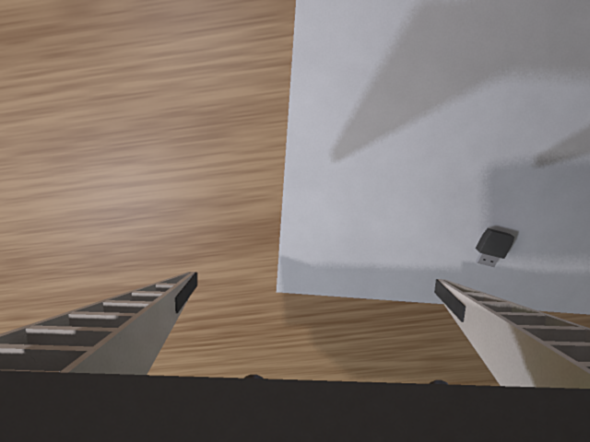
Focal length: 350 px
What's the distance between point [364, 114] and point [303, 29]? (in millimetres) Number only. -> 64
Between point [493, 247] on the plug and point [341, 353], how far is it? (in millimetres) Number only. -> 151
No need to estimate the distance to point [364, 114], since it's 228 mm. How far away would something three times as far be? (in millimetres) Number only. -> 684
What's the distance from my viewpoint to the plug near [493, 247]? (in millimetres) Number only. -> 255
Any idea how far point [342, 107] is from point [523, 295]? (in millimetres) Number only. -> 209
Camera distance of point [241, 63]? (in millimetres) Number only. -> 218
